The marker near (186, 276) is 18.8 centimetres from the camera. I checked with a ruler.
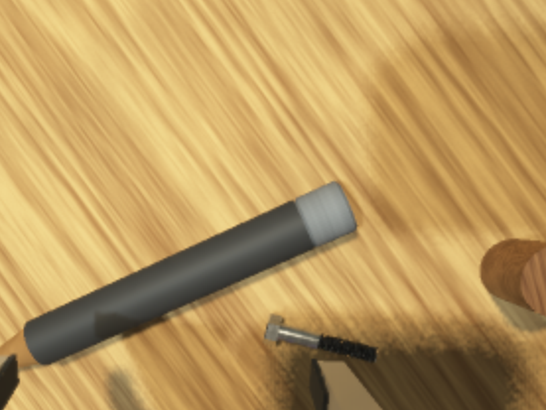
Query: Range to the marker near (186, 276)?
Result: 18.8 centimetres
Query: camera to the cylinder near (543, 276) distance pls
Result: 16.6 centimetres
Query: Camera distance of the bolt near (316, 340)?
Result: 19.6 centimetres
